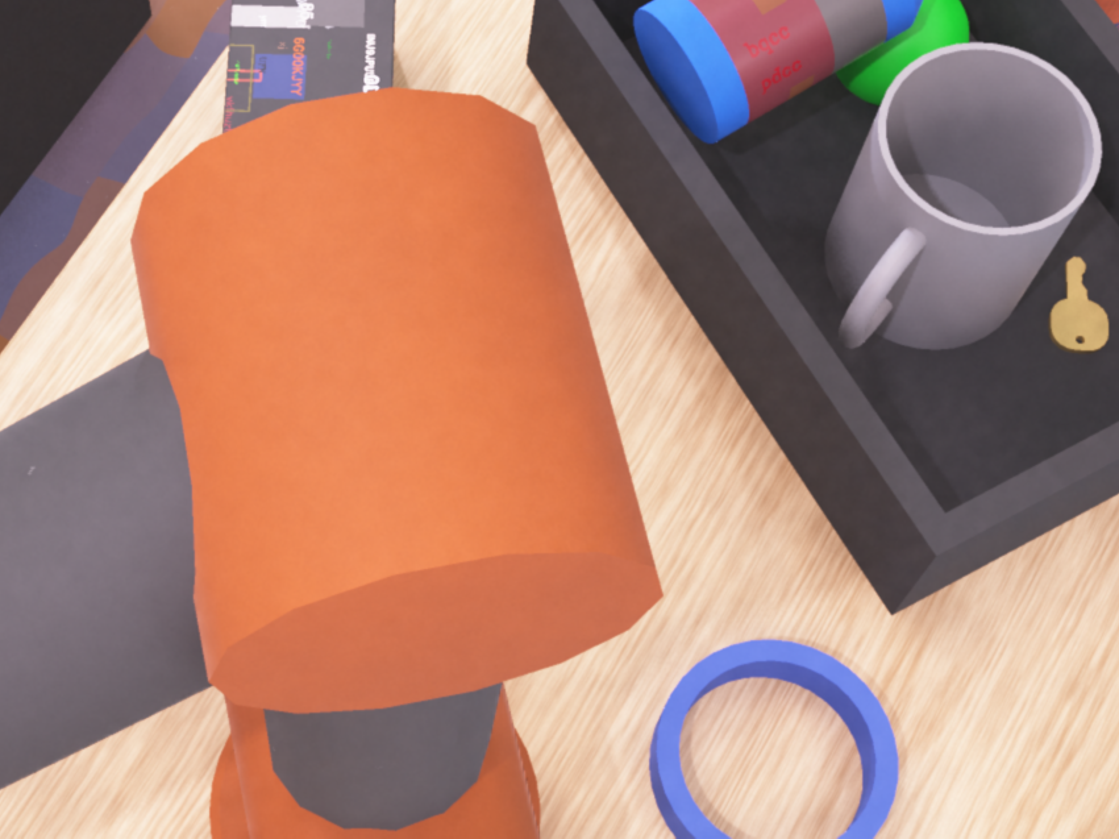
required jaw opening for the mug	8.2 cm
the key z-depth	93.9 cm
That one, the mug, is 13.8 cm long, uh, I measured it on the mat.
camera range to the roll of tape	89.5 cm
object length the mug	13.8 cm
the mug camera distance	98.1 cm
